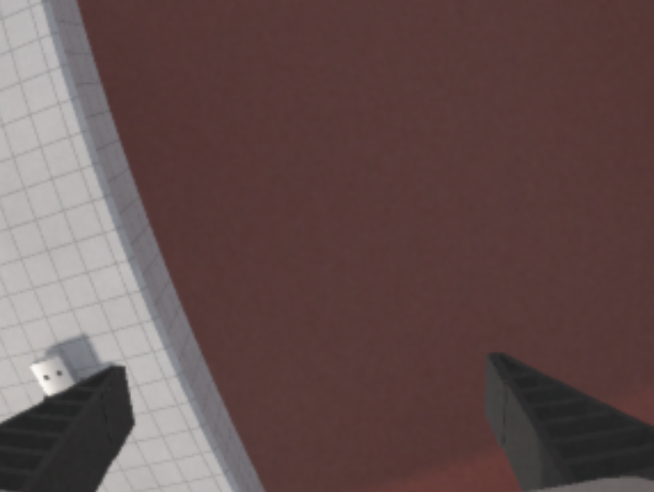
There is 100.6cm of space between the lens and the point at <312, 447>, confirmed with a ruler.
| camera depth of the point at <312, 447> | 100.6cm |
